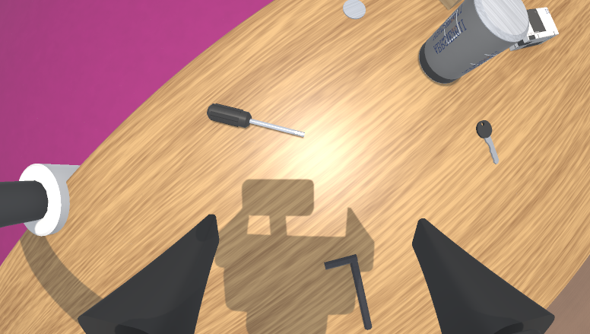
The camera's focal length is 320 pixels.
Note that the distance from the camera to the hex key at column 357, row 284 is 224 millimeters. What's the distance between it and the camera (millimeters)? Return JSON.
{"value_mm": 224}
